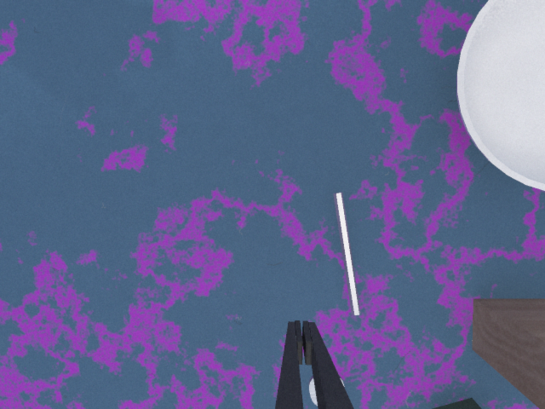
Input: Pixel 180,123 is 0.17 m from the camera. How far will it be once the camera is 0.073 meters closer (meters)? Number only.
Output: 0.097
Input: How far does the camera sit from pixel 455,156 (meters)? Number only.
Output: 0.161
